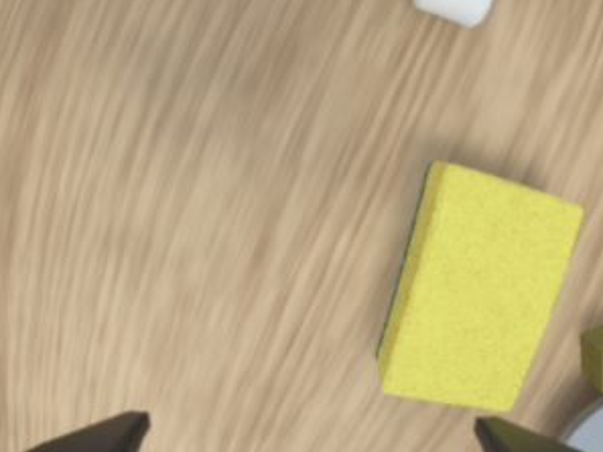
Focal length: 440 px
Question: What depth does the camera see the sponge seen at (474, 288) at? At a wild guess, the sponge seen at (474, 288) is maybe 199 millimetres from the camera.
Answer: 181 millimetres

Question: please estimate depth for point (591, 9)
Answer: 188 millimetres

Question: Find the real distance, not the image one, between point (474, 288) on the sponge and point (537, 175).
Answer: 76 millimetres

